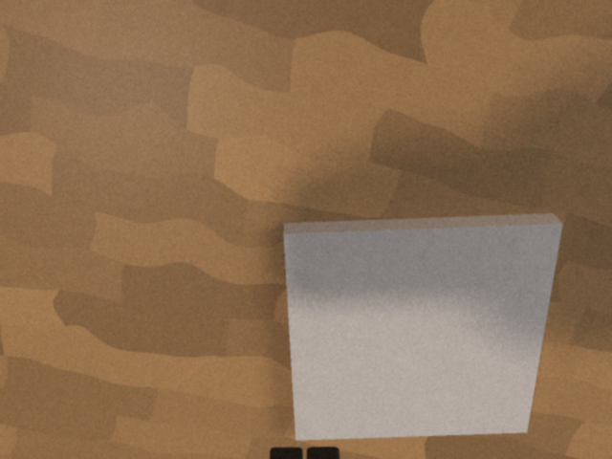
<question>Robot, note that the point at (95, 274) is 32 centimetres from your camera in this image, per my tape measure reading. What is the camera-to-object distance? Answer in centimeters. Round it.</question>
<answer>32 centimetres</answer>
